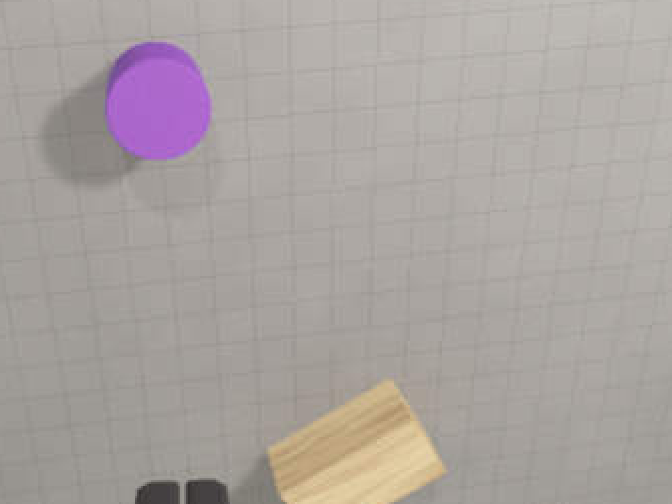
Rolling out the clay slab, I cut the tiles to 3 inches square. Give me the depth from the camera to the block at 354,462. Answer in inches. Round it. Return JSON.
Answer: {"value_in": 14}
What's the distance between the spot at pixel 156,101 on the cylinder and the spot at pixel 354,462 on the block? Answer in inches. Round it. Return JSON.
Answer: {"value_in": 8}
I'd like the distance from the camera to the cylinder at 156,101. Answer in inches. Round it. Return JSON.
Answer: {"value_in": 10}
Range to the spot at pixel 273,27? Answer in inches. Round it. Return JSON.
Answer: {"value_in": 11}
